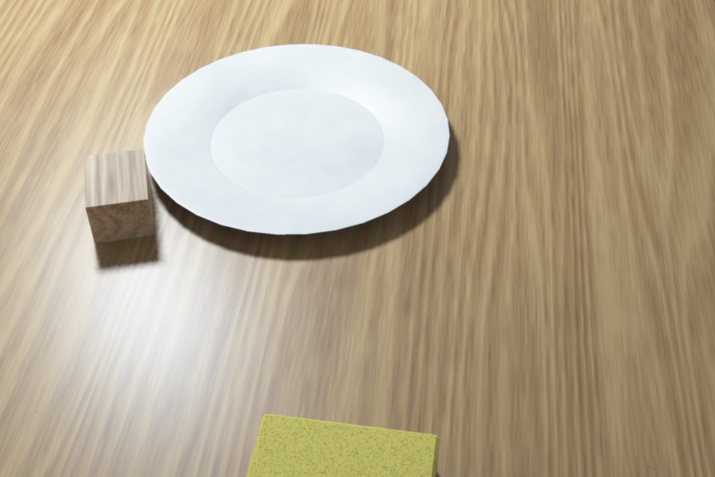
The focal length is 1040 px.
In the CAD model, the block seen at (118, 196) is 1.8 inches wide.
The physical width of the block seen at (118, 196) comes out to 1.8 inches.
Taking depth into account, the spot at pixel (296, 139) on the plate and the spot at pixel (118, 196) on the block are 6.3 inches apart.
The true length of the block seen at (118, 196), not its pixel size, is 2.6 inches.
